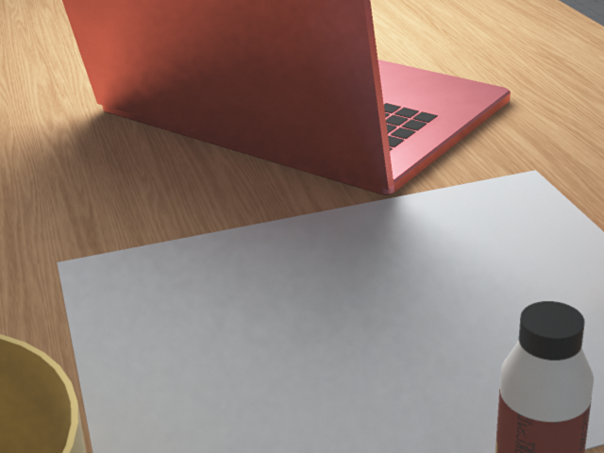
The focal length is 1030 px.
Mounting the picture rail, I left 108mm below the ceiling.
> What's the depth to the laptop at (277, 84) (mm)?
810
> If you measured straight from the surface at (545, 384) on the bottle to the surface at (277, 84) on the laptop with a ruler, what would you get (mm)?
399
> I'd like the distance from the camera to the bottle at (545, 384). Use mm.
484
